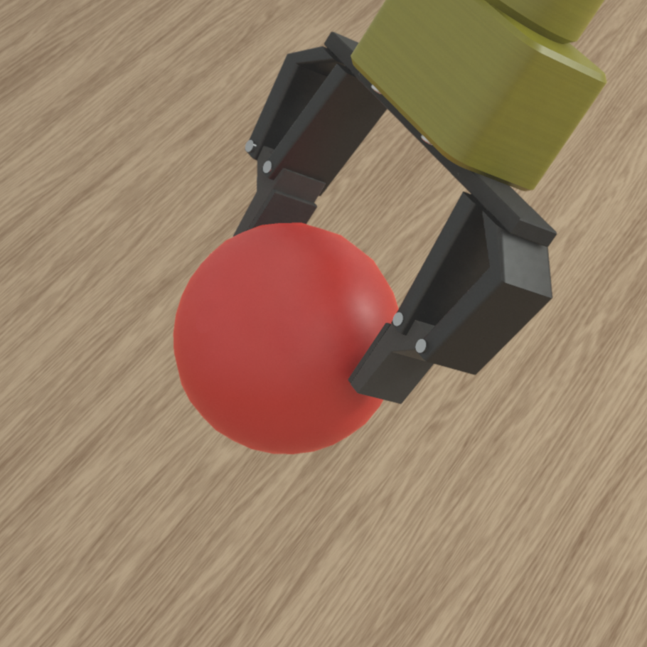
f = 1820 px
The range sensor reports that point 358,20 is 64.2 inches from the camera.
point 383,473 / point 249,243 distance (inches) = 19.8
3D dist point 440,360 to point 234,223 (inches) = 30.4
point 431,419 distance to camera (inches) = 46
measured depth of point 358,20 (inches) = 64.2
